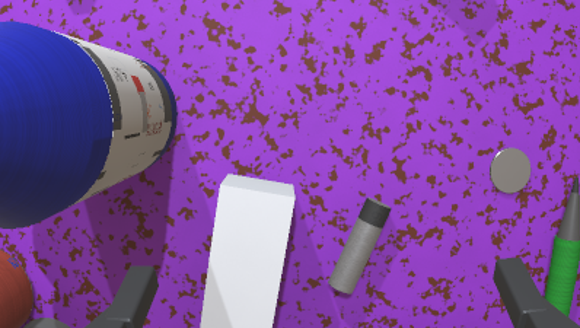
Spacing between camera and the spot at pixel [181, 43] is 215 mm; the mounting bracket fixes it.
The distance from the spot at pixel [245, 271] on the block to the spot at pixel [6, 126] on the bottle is 118 mm.
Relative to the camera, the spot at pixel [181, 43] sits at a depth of 215 mm.
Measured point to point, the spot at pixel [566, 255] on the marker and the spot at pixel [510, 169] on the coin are 49 mm apart.
